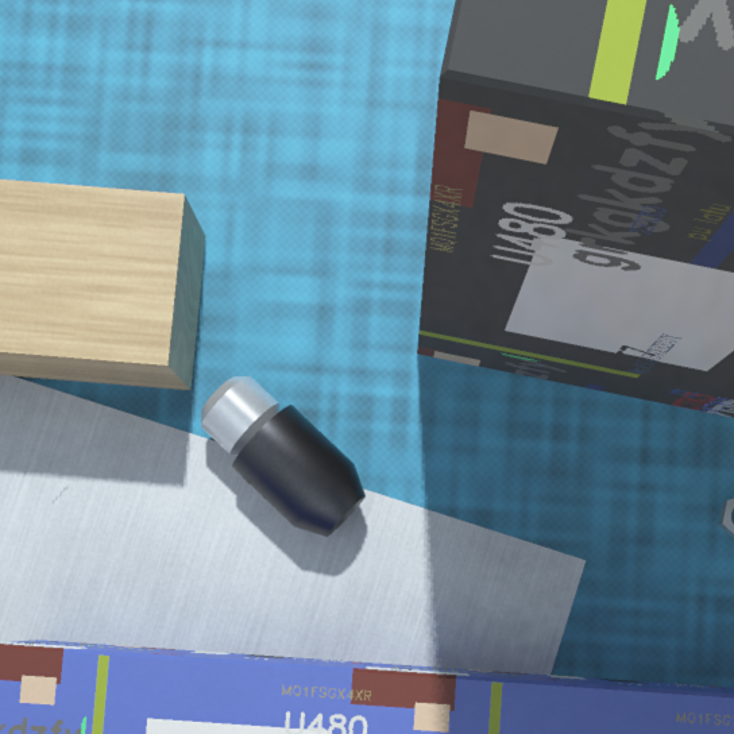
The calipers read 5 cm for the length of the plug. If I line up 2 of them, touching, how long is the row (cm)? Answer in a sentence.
Going by the figure you gave, it's 10 cm.
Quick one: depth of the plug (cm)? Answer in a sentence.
The plug has a depth from the camera of 38.6 cm.
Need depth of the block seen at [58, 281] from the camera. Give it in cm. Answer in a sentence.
The block seen at [58, 281] is at a depth of 37.3 cm.
